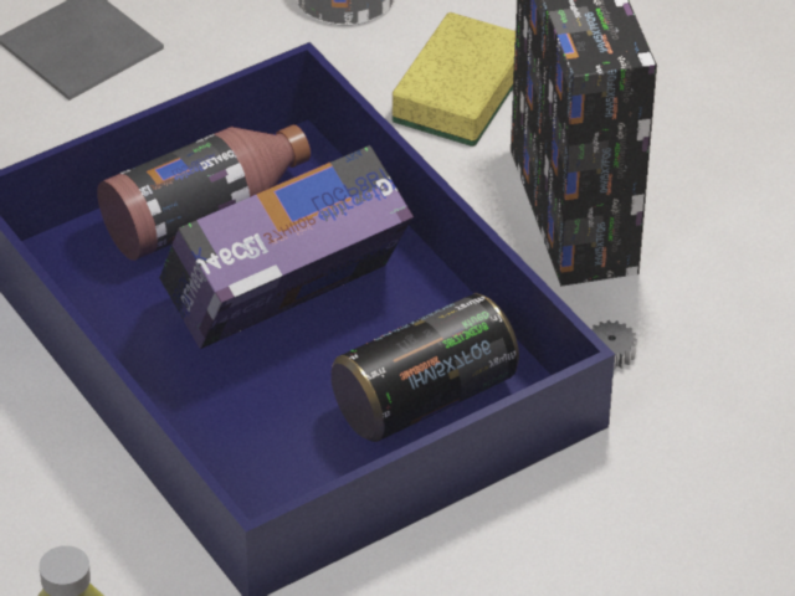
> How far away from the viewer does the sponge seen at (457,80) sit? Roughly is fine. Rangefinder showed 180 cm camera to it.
180 cm.
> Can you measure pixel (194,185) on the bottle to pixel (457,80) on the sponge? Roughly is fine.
Roughly 19 cm.
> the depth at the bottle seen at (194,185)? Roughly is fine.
Roughly 170 cm.
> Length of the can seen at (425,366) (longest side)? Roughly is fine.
Roughly 10 cm.
